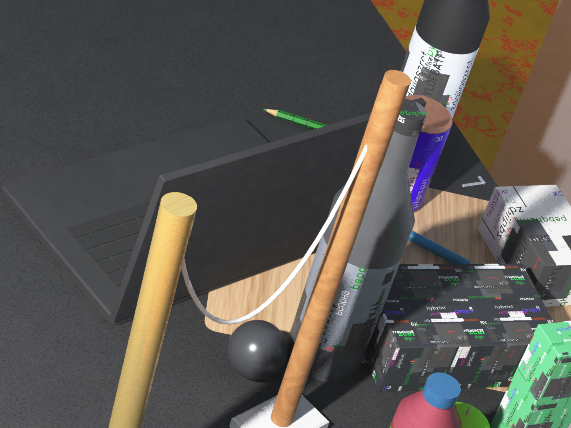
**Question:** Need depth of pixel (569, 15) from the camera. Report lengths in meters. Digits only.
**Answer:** 2.12

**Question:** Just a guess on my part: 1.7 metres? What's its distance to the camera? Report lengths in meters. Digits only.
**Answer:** 2.12

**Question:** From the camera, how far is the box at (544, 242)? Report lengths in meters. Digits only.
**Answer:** 1.55

